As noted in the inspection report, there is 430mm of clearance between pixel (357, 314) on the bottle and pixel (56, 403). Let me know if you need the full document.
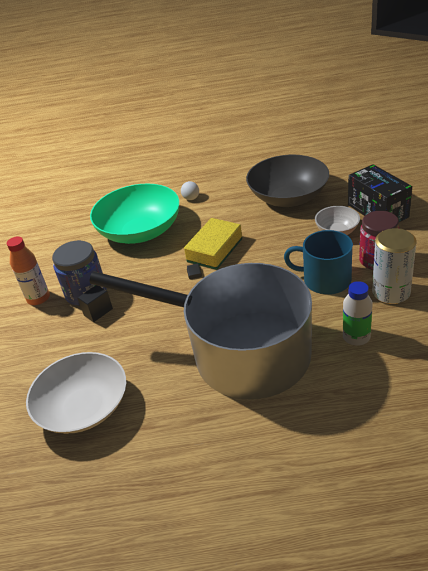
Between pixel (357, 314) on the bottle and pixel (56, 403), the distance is 430mm.
